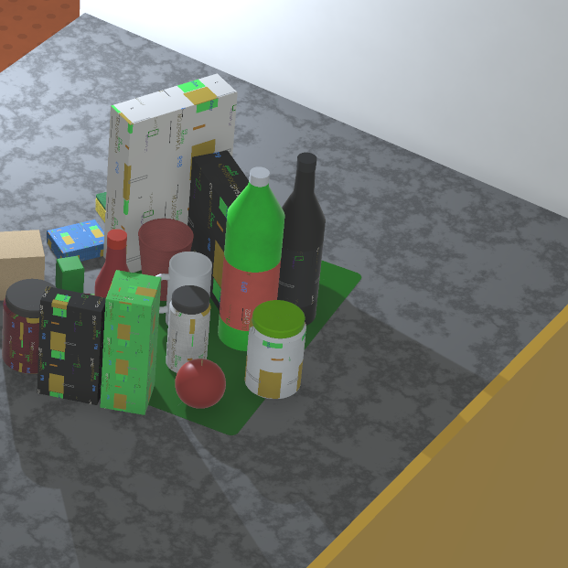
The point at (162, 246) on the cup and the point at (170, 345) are 24 cm apart.
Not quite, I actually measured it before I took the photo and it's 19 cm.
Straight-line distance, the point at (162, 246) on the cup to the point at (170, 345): 19 cm.
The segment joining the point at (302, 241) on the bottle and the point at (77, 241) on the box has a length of 33 cm.
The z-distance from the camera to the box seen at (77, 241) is 383 cm.
